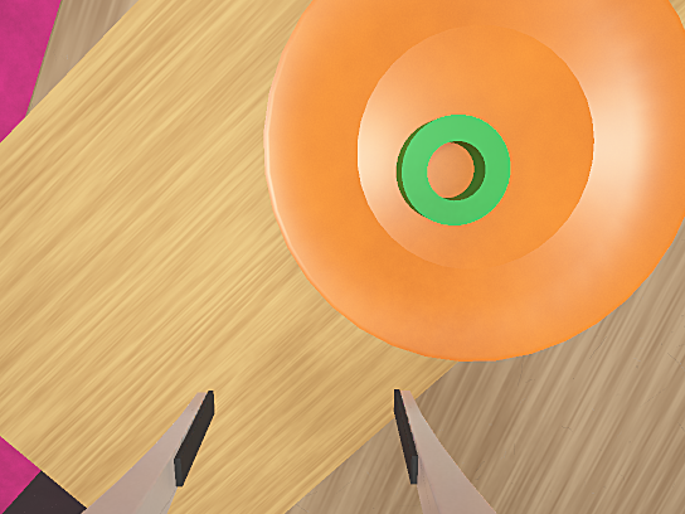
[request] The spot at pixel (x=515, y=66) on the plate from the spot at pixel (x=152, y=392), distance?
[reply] 29 cm
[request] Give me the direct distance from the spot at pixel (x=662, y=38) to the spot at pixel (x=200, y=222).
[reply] 27.4 cm
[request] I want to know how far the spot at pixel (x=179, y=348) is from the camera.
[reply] 28.7 cm
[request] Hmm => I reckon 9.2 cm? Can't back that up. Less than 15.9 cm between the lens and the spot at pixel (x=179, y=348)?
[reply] no
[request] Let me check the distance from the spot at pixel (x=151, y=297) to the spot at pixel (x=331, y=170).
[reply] 13.2 cm
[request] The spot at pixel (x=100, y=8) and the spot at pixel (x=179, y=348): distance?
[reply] 19.8 cm
